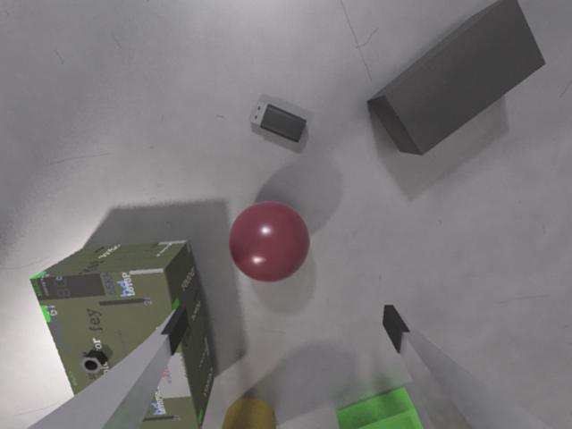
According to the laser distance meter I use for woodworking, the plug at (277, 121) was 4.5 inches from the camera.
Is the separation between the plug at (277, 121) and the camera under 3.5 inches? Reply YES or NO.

NO

